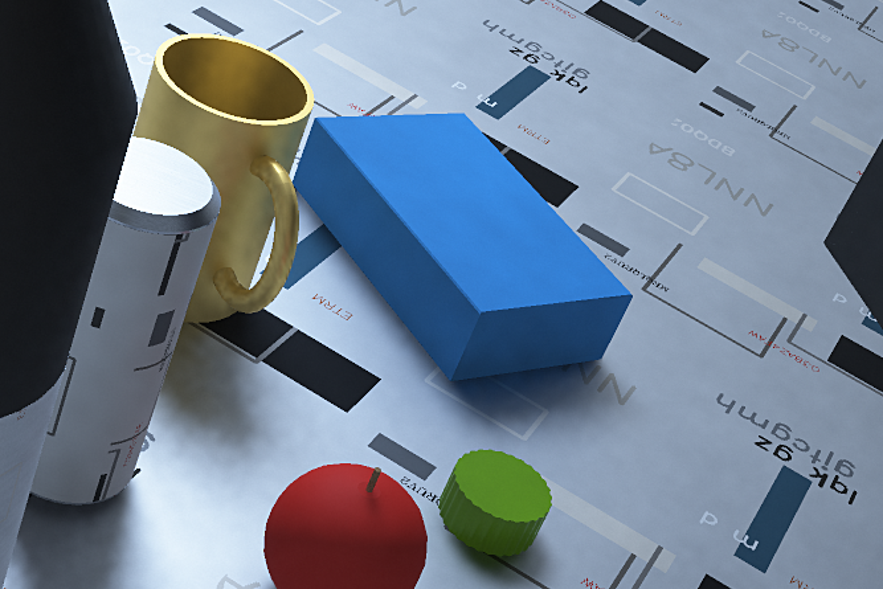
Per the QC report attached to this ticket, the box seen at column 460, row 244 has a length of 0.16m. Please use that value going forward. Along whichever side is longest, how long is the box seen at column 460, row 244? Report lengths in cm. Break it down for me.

True span = 16.0 cm (your figure)
So the length is 16.0 cm.
